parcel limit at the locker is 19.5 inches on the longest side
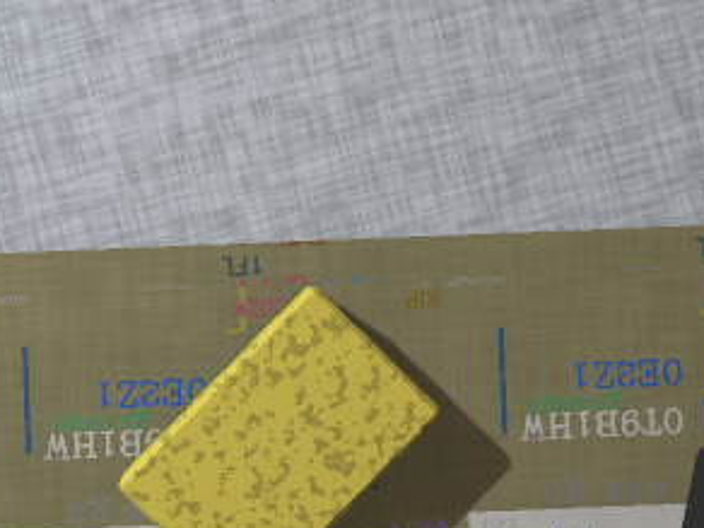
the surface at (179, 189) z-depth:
15 inches
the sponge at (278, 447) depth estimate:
14.2 inches
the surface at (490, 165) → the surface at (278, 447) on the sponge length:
5.2 inches
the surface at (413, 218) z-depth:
15.4 inches
